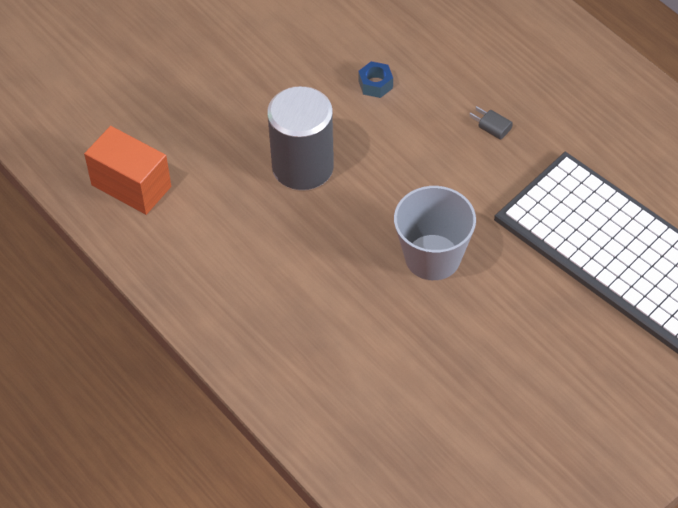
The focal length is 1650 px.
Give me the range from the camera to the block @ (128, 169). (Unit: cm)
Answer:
189 centimeters, roughly.
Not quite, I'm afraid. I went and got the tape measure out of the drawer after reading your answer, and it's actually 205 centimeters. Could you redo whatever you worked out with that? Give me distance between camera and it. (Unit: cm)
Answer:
It's 205 centimeters, as stated.
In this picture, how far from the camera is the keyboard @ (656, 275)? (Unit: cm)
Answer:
The camera is 201 centimeters from the keyboard @ (656, 275).
